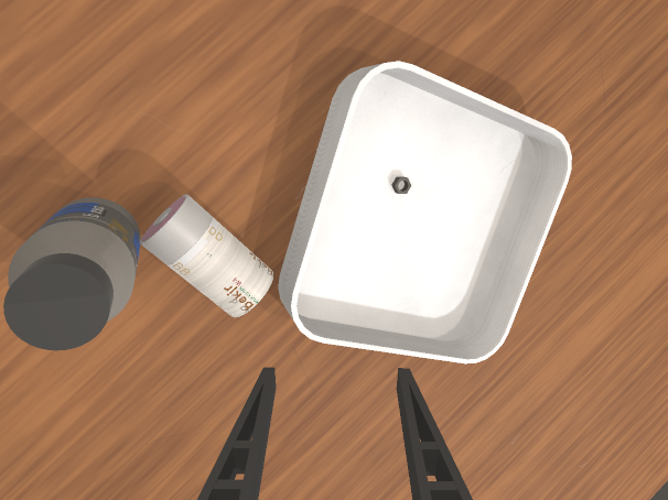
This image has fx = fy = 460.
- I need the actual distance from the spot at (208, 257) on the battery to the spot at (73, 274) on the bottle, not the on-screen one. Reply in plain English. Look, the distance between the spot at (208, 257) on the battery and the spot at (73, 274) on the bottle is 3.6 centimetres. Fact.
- 3.6 centimetres, going by the figure you gave.
